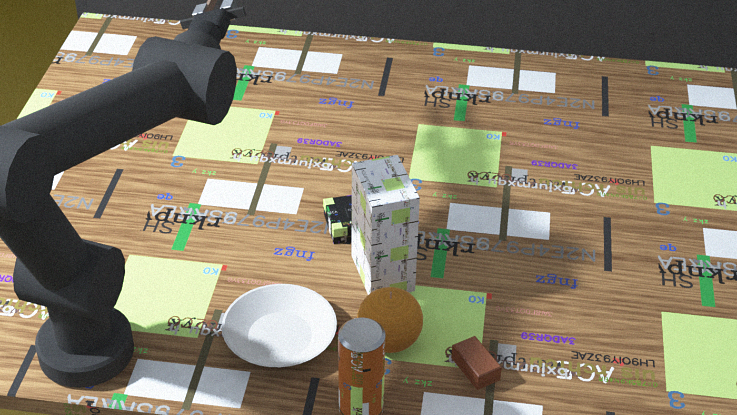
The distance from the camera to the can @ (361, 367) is 1.32 metres.
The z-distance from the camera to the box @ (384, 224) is 1.46 metres.
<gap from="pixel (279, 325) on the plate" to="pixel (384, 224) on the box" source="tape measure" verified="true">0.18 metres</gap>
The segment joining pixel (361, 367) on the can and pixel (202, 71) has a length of 0.36 metres.
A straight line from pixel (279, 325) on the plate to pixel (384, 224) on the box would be 0.18 metres long.
